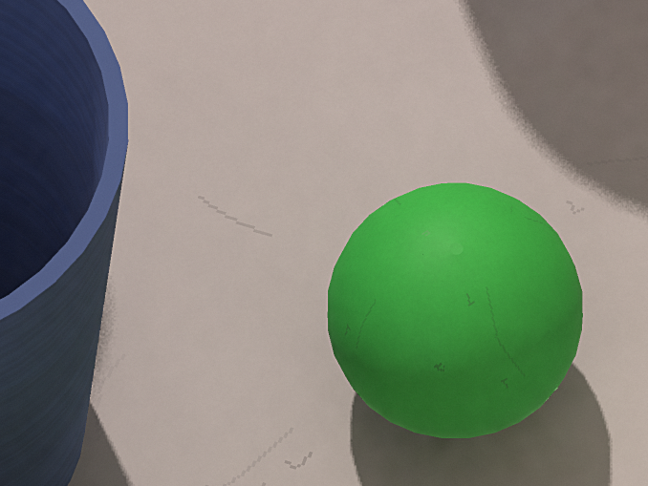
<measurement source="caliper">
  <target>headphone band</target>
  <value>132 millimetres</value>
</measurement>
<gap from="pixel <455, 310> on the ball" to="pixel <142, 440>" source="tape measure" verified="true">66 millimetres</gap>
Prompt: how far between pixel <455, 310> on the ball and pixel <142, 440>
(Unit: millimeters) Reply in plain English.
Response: It comes to 66 millimetres.

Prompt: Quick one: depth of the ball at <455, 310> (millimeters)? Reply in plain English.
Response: The depth is 838 millimetres.

